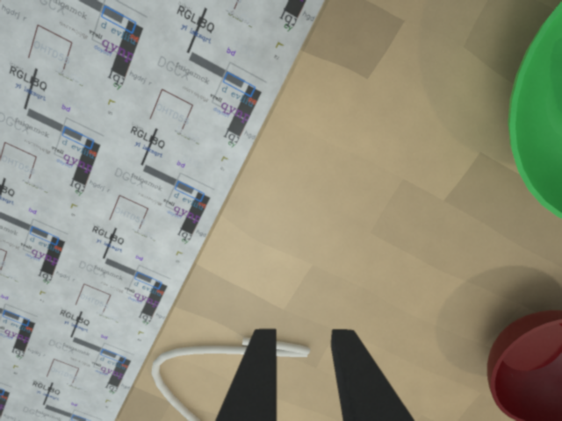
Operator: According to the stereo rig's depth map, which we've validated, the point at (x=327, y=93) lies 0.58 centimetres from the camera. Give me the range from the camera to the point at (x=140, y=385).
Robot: about 33.2 centimetres
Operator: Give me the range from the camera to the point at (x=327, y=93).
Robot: It looks closer to 25 centimetres, so I'd double-check that 0.58 centimetres.
